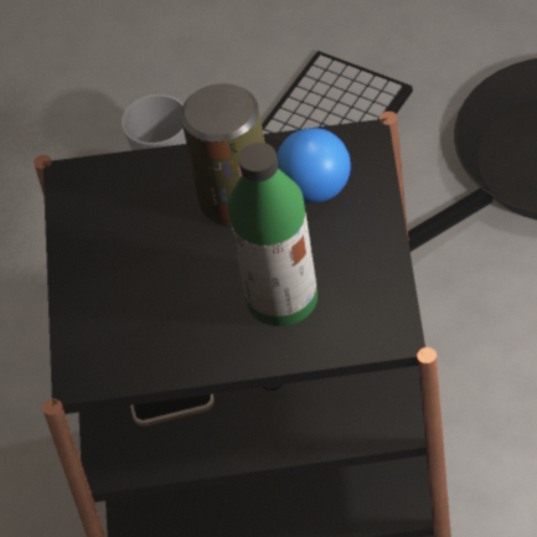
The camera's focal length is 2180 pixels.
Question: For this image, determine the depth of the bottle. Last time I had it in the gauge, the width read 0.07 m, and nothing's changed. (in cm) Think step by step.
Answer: Real span = 7.0 cm (as stated)
Endpoints: (235, 241), (307, 227)
Span in pixels = √((307 − 235)² + (241 − 227)²) = 73 px
Distance = focal length × real span / span in pixels = 2180 × 7.0 / 73 = 209.0 cm
